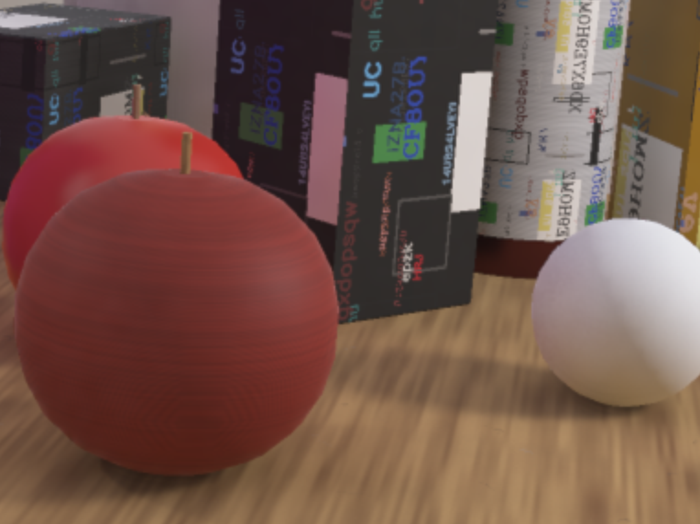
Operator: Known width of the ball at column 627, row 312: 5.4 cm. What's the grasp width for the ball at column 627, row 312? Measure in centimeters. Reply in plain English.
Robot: Measured across, the ball at column 627, row 312 comes to 5.4 cm.
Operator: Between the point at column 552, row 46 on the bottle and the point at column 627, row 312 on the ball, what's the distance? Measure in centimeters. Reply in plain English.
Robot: The 3D distance between the point at column 552, row 46 on the bottle and the point at column 627, row 312 on the ball comes to 18.7 cm.
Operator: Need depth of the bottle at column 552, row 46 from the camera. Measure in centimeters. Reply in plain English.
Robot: Seen from the camera, the bottle at column 552, row 46 lies at a depth of 71.6 cm.
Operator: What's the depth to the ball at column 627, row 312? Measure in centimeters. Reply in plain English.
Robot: The range from the camera to the ball at column 627, row 312 is 55.3 cm.
